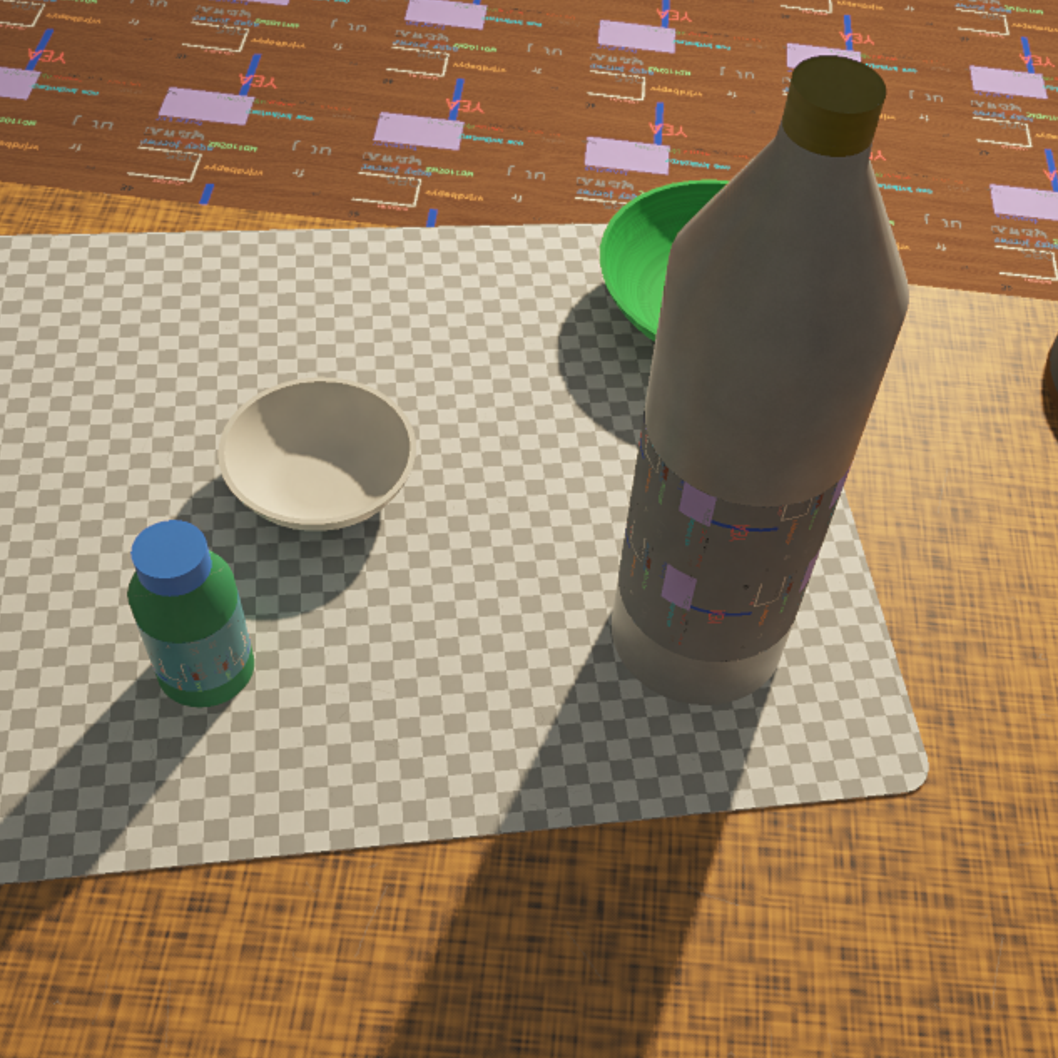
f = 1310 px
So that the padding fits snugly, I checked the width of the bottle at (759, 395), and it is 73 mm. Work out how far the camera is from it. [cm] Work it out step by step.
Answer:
Physical span: about 7.3 cm, as given
Edge pixels: (655, 340), (868, 417)
Span in pixels = sqrt((868 - 655)^2 + (417 - 340)^2) = 226 px
Depth = focal length * physical span / span in pixels = 1310 * 7.3 / 226 = 42.3 cm
